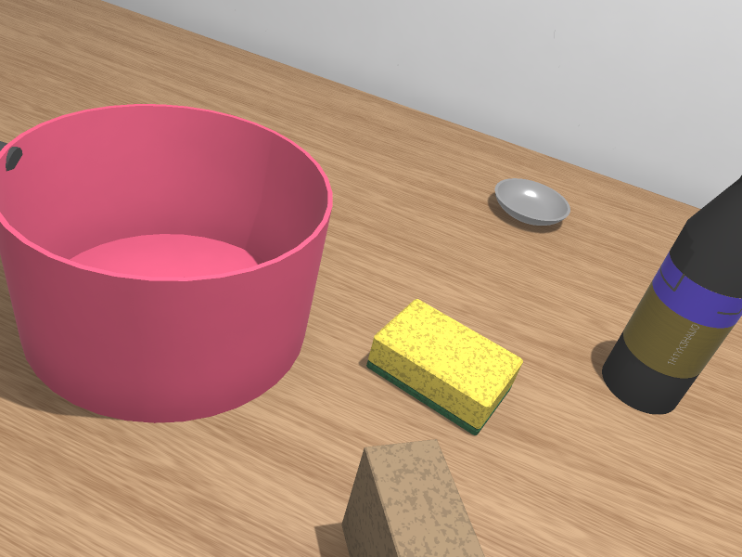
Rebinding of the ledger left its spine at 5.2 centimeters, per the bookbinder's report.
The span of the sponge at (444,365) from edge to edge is 6.3 centimeters.
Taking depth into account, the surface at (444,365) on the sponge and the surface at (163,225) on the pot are 25.7 centimeters apart.
